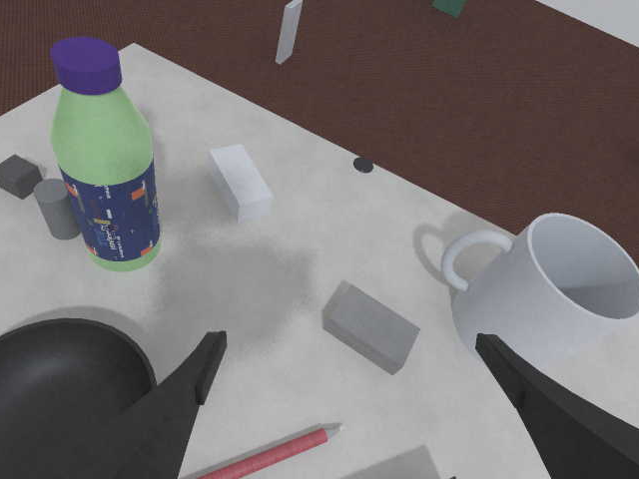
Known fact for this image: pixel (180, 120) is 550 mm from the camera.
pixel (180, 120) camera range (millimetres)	550
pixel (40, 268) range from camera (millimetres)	387
